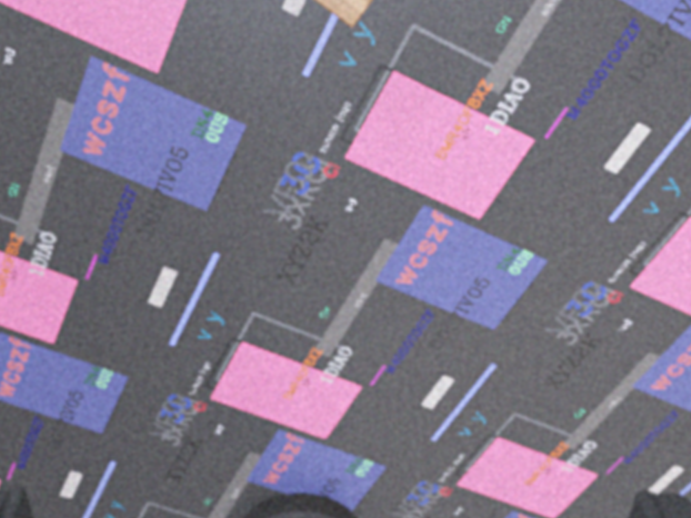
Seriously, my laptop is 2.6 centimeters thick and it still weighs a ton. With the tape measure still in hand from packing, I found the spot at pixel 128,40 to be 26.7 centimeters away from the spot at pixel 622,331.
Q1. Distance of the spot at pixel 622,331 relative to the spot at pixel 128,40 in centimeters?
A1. 26.7 centimeters.

